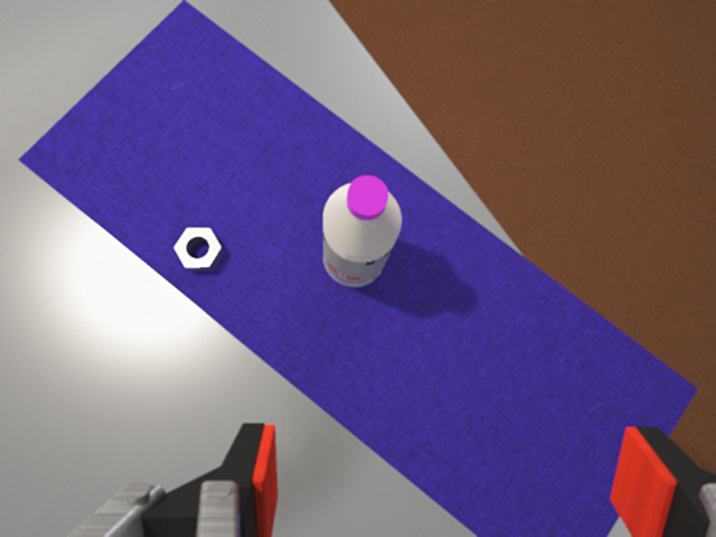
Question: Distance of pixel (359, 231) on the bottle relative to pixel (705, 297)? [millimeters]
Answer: 1449

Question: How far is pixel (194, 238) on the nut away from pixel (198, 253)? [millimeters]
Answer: 18

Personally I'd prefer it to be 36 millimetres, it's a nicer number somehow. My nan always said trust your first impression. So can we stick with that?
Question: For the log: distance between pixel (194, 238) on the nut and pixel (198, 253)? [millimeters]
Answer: 18

